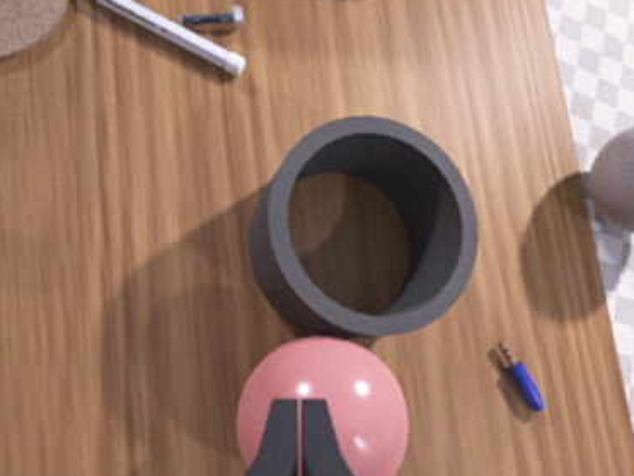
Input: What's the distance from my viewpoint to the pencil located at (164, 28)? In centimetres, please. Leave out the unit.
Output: 24
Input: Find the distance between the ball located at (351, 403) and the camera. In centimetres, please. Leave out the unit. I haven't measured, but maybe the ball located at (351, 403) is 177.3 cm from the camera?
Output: 16.8
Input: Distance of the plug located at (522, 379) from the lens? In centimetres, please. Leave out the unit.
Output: 25.5
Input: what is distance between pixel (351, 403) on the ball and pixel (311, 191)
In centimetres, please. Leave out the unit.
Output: 11.6
